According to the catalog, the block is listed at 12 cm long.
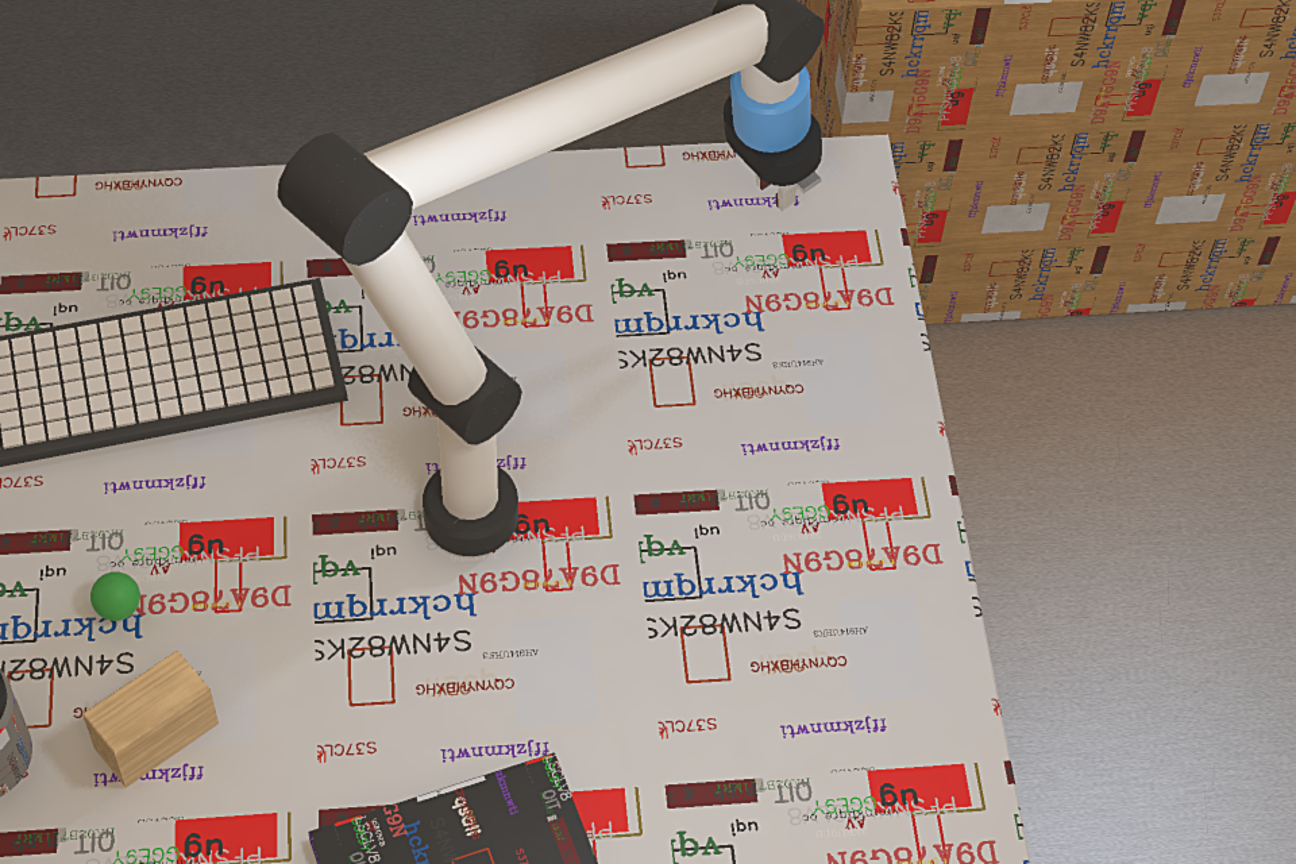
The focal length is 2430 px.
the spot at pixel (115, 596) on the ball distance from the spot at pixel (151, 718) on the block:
16 cm
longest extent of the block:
12 cm
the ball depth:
241 cm
